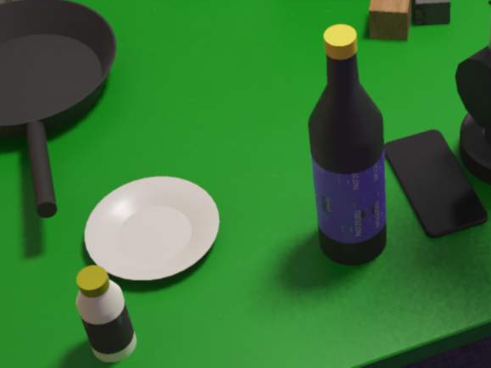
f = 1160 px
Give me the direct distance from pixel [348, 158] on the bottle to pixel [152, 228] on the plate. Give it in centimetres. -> 29.1
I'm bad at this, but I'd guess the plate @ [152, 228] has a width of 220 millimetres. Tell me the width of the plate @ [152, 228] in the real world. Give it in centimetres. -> 14.9
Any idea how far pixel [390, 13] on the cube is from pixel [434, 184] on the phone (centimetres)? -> 26.9
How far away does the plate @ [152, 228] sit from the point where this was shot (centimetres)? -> 131.3
